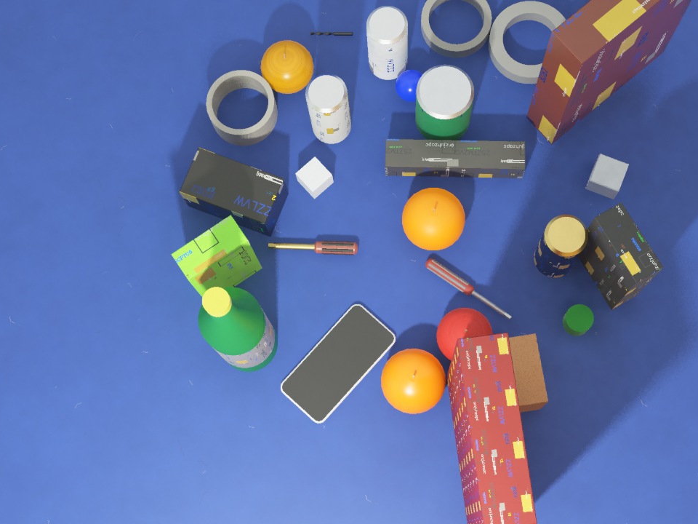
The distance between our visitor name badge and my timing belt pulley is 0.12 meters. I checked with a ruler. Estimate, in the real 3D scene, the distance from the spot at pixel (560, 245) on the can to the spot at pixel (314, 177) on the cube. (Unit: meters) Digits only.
0.34
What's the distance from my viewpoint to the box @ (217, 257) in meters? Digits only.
1.5
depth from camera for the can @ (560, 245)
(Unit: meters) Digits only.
1.51
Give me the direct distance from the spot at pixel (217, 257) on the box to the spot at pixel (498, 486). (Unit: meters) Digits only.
0.45
